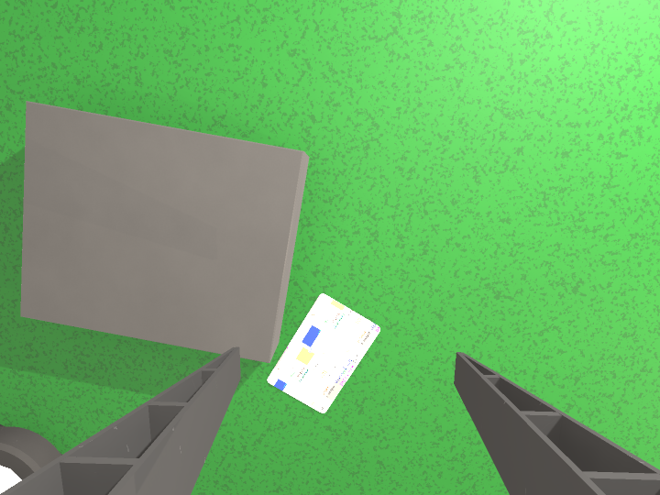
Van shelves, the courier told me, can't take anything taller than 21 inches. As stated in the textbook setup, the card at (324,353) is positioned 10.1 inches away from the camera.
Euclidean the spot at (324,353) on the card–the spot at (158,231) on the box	5.8 inches
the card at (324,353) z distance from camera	10.1 inches
